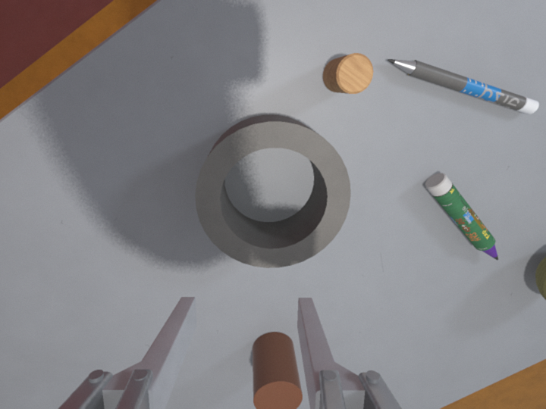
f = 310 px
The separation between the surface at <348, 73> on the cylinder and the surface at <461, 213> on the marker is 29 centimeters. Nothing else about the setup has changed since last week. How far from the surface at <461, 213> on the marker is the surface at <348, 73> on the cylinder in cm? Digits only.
29
